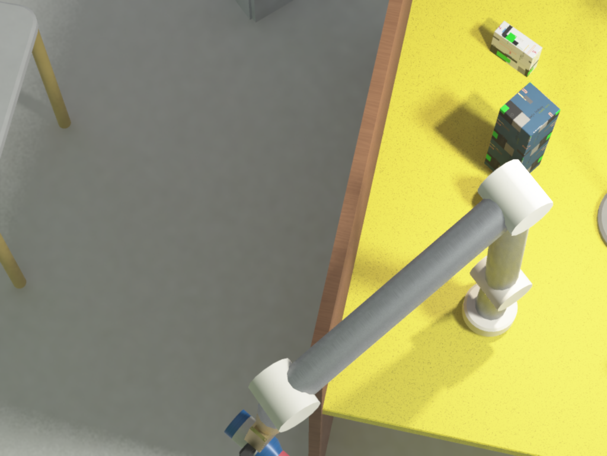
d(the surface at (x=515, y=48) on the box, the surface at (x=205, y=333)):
0.9 m
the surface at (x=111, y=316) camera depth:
3 m
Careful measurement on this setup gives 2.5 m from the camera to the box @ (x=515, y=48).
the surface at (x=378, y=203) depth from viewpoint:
2.5 m
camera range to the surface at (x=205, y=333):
3 m
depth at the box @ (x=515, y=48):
2.5 m
